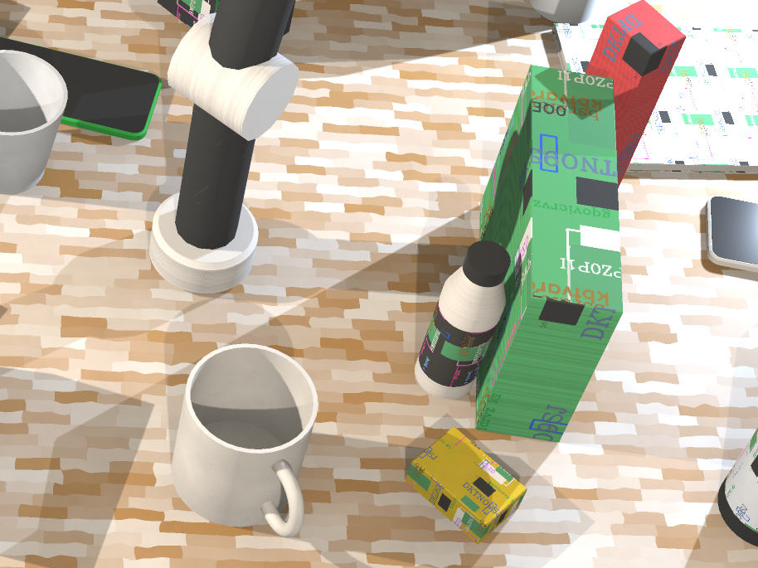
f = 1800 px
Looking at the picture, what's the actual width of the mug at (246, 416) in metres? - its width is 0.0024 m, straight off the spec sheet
About 0.08 m, going by the photo. Is 0.0024 m a typo?
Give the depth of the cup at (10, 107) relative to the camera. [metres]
1.37 m
